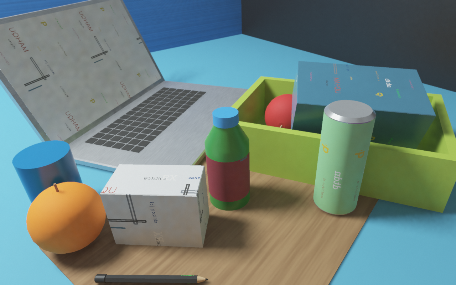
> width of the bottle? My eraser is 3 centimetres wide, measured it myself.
The bottle: about 5.1 centimetres.
